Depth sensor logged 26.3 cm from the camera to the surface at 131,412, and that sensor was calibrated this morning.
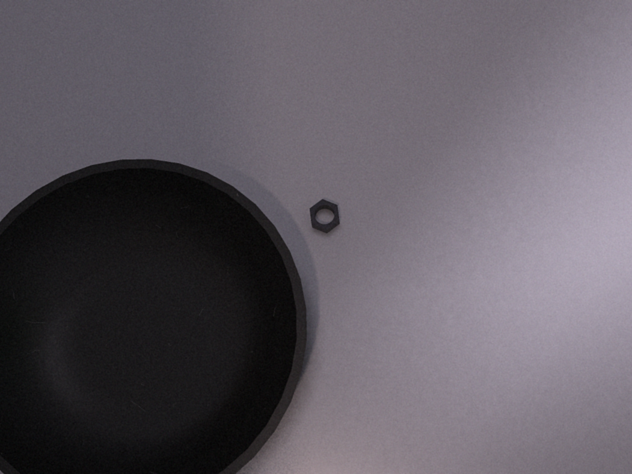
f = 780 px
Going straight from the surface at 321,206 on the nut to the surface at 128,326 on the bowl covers 7.8 cm.
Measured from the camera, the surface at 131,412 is 26.3 cm away.
